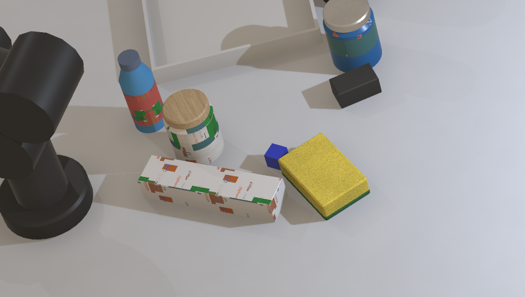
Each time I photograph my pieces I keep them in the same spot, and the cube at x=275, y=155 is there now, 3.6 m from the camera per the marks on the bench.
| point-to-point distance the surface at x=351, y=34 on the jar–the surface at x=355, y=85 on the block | 0.1 m. |
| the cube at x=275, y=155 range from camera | 3.6 m. |
